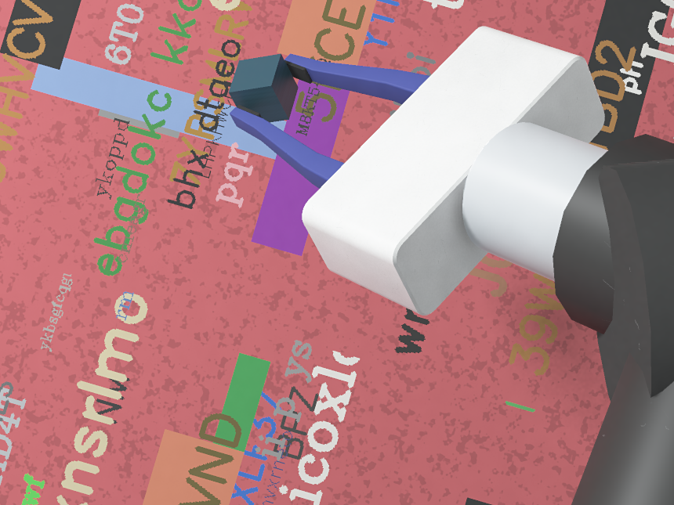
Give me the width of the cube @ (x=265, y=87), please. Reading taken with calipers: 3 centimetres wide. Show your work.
Physical size ≈ 3.0 cm (given)
Answer: 3.0 cm
